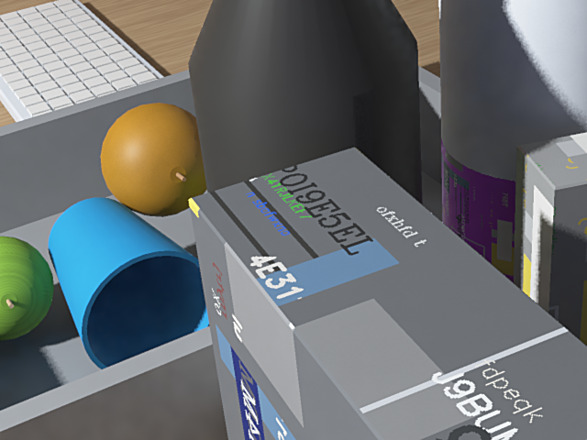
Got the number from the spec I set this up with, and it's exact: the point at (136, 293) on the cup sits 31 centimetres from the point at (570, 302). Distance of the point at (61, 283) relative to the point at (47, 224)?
15.6 centimetres
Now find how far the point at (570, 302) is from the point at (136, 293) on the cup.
31 centimetres
